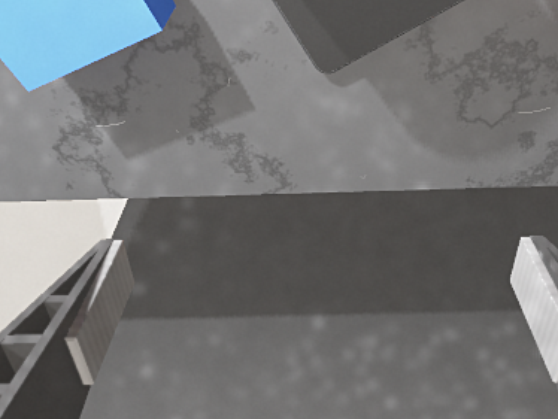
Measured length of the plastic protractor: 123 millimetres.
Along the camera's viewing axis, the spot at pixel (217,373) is 711 millimetres out.
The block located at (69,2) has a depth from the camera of 302 millimetres.
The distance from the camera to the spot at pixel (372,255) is 852 millimetres.
